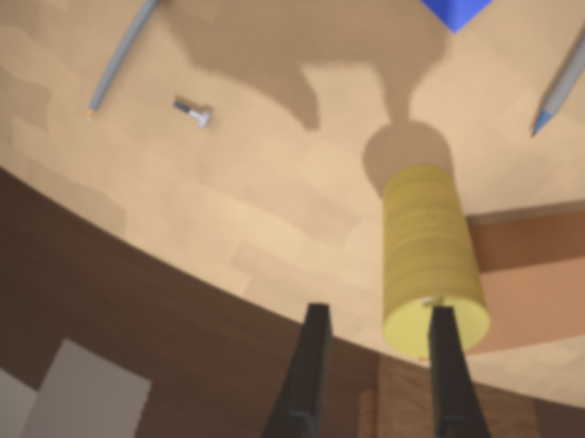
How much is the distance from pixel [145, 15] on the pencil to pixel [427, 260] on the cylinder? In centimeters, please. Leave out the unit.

16.6

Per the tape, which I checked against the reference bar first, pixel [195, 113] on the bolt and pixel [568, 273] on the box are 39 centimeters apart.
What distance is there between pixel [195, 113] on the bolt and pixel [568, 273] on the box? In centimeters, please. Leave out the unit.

39

